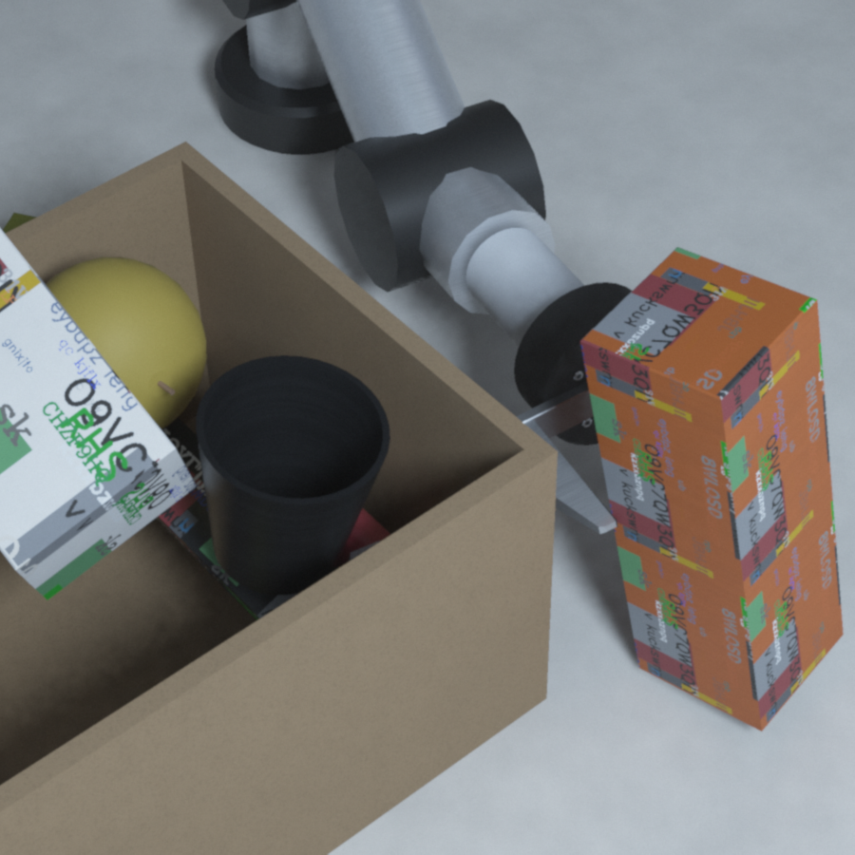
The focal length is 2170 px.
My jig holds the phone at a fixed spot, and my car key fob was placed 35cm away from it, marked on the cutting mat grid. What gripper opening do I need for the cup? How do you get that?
Depth ≈ 87.5 cm
Opposite edges: (197, 433), (361, 509)
Size in pixels = √((361 - 197)² + (509 - 433)²) = 181 px
Real size = depth · size in pixels / focal length = 87.5 · 181 / 2170 = 7.3 cm
